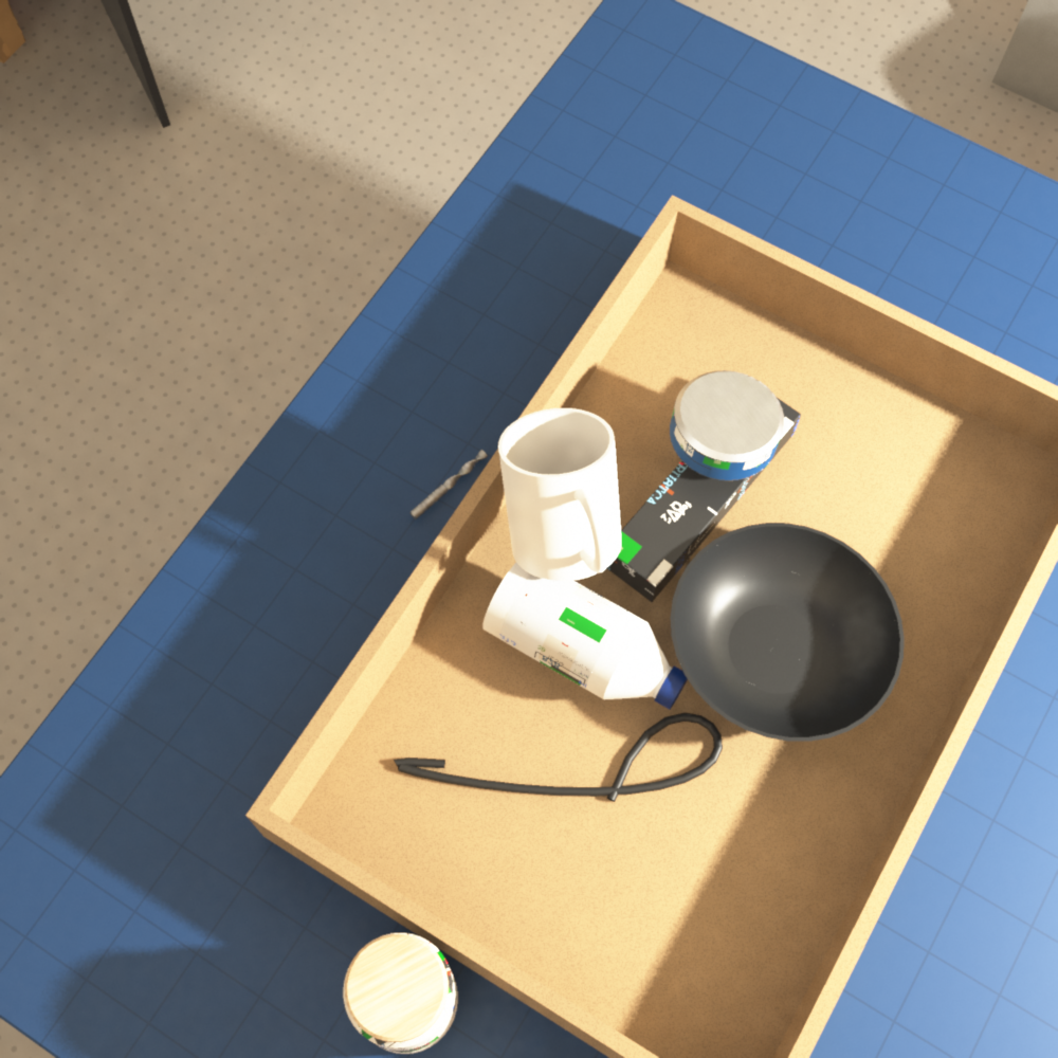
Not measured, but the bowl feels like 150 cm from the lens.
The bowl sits 110.2 cm from the camera.
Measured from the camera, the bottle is 103.8 cm away.
